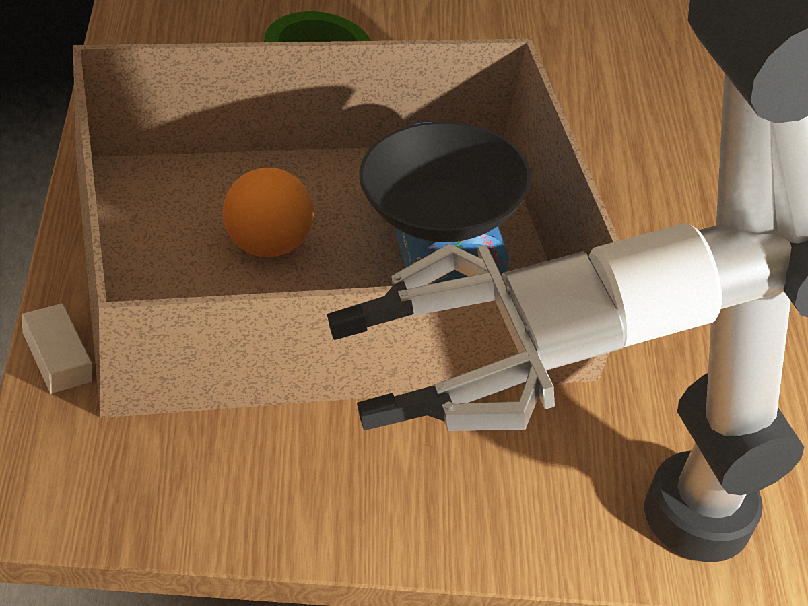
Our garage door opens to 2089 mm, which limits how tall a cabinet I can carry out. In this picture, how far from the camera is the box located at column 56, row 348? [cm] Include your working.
Real size ≈ 3.6 cm
Edges: (34, 357), (78, 337)
Size in the image = √((78 − 34)² + (357 − 337)²) = 48 px
Focal length ≈ 1470 px
Depth = focal length × real size ÷ size in the image = 1470 × 3.6 ÷ 48 = 110.2 cm
